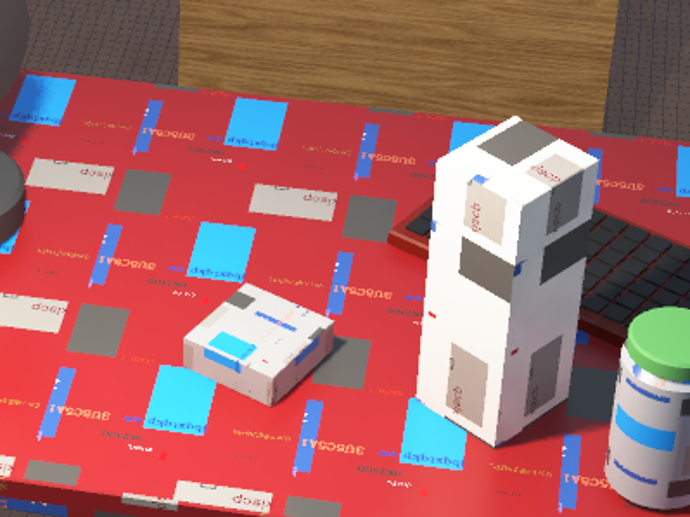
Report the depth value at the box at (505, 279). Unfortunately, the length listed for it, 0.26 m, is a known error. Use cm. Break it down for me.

Actual size: about 22.9 cm
Endpoints: (481, 440), (523, 119)
Size in pixels = sqrt((523 - 481)^2 + (440 - 119)^2) = 324 px
Focal length: about 2630 px
Depth = focal length * actual size / size in pixels = 2630 * 22.9 / 324 = 185.9 cm
